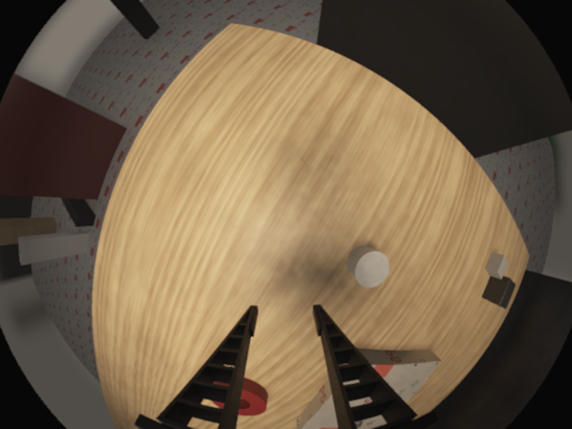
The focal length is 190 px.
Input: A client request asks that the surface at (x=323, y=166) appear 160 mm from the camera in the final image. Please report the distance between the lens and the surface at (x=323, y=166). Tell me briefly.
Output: It's 151 mm away.
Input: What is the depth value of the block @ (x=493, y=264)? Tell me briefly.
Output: Approximately 133 mm.
